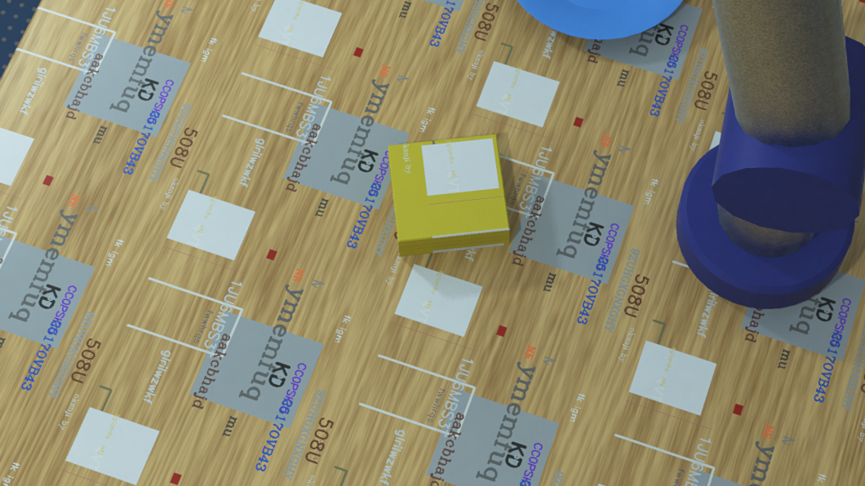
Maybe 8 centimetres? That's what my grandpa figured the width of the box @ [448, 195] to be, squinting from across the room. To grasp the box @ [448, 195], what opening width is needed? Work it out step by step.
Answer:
Depth ≈ 133.4 cm
Opposite edges: (393, 201), (503, 189)
Size in the image = √((503 - 393)² + (201 - 189)²) = 111 px
Focal length ≈ 2000 px
Physical size = depth × size in the image / focal length = 133.4 × 111 / 2000 = 7.4 cm
